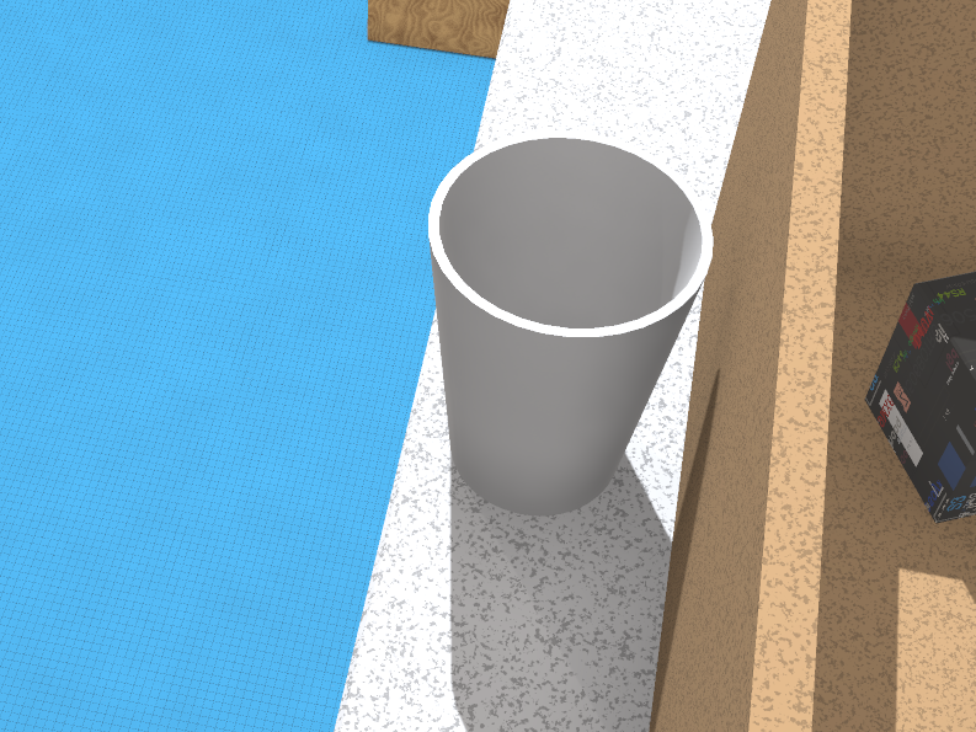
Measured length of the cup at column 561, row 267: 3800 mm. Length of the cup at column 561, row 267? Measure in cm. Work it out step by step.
3800 mm can't be right, so I'll go by the picture.
Distance: about 47.7 cm
Opposite edges: (460, 474), (614, 139)
Size in the image = sqrt((614 - 460)^2 + (474 - 139)^2) = 369 px
Focal length: about 1590 px
Actual size = distance * size in the image / focal length = 47.7 * 369 / 1590 = 11.1 cm
